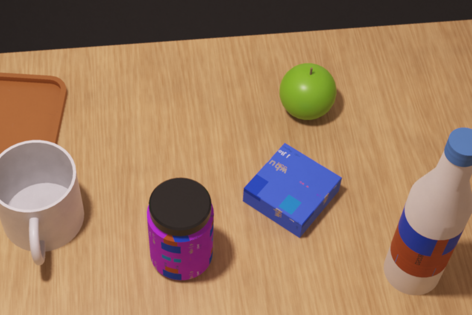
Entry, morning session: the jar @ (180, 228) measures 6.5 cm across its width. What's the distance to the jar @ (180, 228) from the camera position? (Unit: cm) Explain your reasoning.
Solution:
True size ≈ 6.5 cm (given)
Edges: (148, 228), (213, 228)
Apparent size = 213 − 148 = 65 px
Focal length ≈ 890 px
Distance from the camera = focal length × true size ÷ apparent size = 890 × 6.5 ÷ 65 = 89.0 cm
